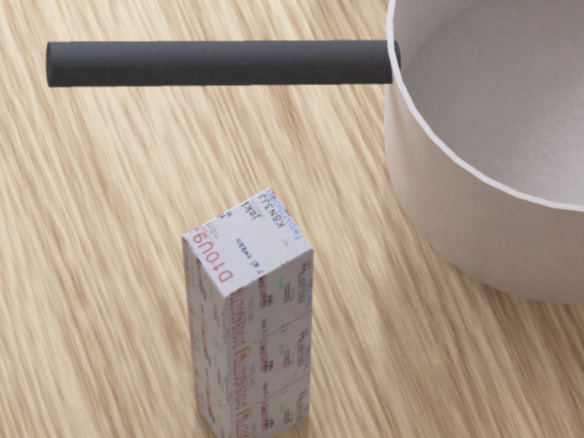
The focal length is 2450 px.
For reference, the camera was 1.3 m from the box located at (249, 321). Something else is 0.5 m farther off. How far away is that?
1.8 m

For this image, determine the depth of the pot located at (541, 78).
1.578 m

